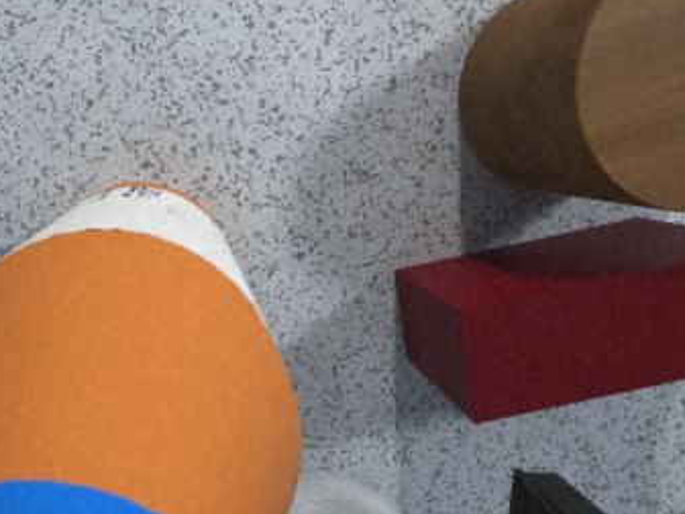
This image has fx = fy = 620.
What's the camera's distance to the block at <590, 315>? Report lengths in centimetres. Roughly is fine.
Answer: Roughly 15 cm.
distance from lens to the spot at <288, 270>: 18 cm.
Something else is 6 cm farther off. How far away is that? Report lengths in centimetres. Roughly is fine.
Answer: That would be 24 cm.
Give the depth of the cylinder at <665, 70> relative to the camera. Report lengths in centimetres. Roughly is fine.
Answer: That's 14 cm.
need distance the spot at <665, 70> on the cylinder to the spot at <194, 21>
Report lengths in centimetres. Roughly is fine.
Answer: I get 11 cm.
